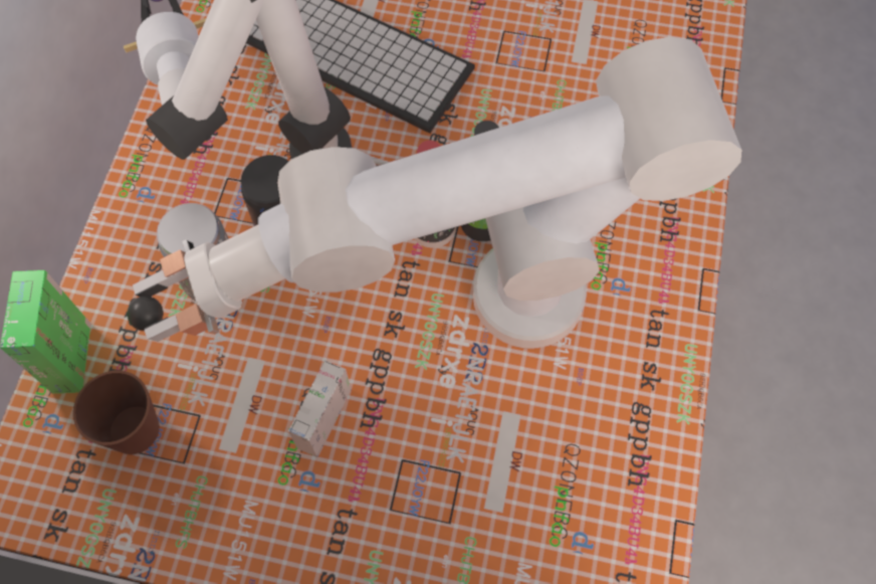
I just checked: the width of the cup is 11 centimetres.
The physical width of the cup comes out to 11 centimetres.
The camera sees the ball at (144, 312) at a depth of 126 centimetres.
